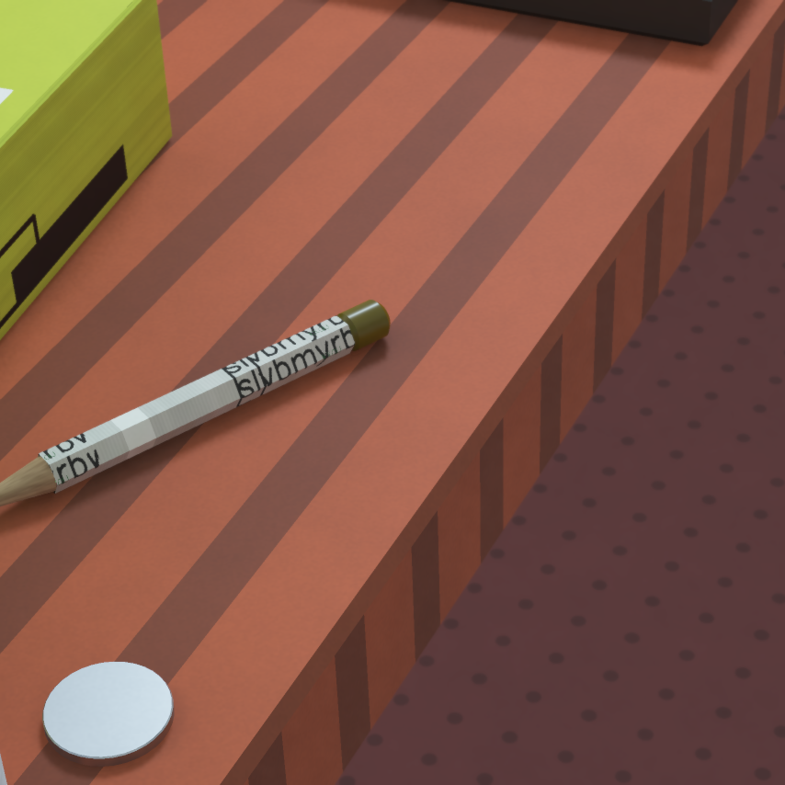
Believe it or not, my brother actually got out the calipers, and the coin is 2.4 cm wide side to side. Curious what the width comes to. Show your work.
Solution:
Physical span: about 2.4 cm (your figure)
There's nothing to calculate: the width is 2.4 cm.
